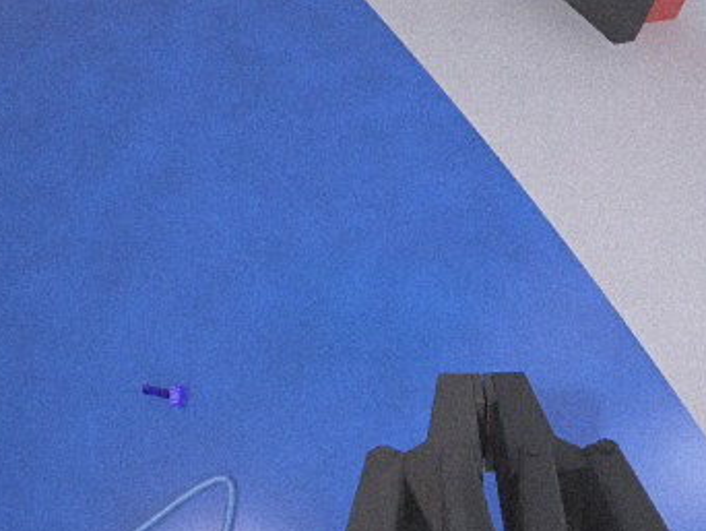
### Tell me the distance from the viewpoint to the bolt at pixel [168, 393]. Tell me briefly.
It's roughly 304 millimetres from the lens.

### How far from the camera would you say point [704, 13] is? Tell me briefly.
Close to 1806 millimetres.

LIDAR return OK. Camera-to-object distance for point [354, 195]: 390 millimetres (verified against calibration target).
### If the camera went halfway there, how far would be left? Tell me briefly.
That comes to 195 millimetres.

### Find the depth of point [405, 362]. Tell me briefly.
That's 326 millimetres.

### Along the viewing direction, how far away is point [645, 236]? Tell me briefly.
Depth: 1140 millimetres.

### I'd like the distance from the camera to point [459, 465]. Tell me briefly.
That's 94 millimetres.

